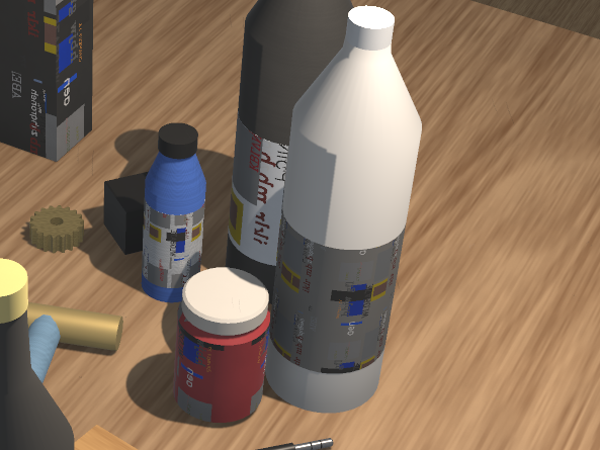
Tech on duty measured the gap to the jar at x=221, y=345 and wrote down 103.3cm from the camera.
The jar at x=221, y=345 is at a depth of 103.3cm.
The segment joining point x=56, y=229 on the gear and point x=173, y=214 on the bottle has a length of 13.7cm.
